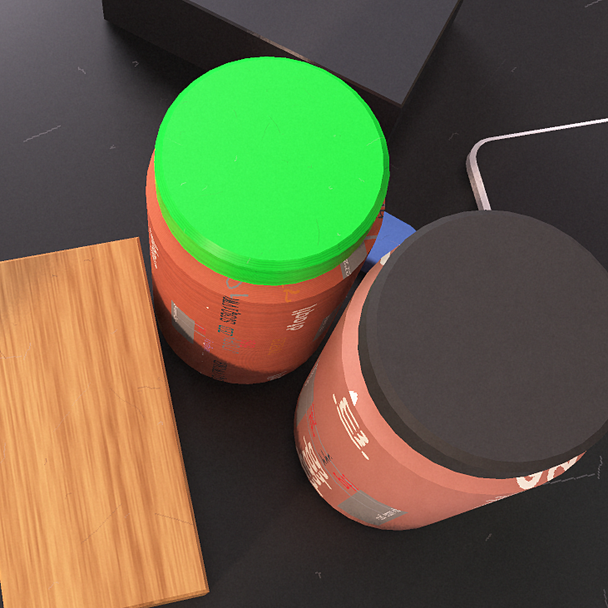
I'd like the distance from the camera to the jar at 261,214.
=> About 24 centimeters.
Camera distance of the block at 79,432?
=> About 28.7 centimeters.
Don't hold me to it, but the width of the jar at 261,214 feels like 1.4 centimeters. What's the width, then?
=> About 6.2 centimeters.
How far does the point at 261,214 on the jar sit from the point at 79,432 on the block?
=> About 9.3 centimeters.
